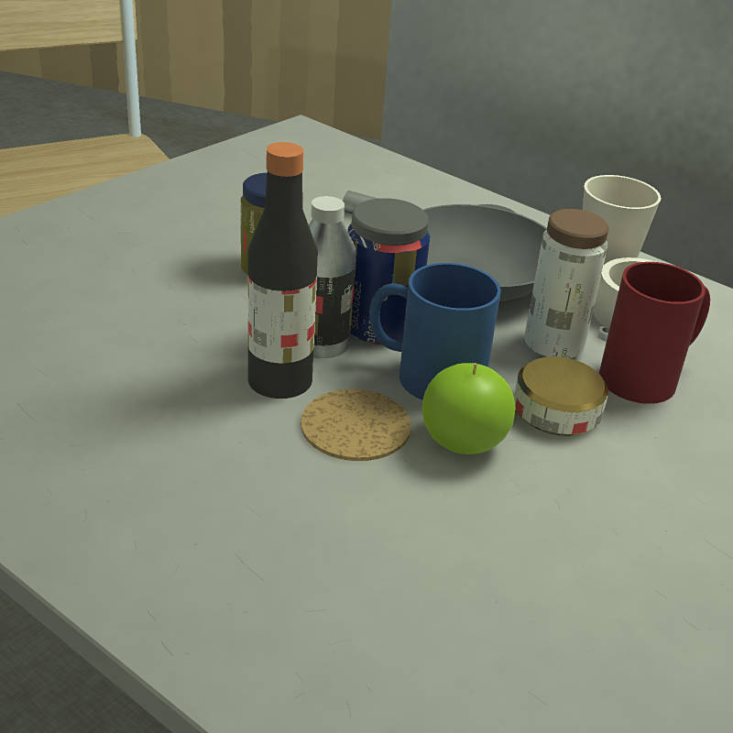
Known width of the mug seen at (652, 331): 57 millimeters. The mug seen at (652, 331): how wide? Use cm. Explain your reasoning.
Actual span = 5.7 cm (from the question)
No estimate is needed, so the answer is 5.7 cm.
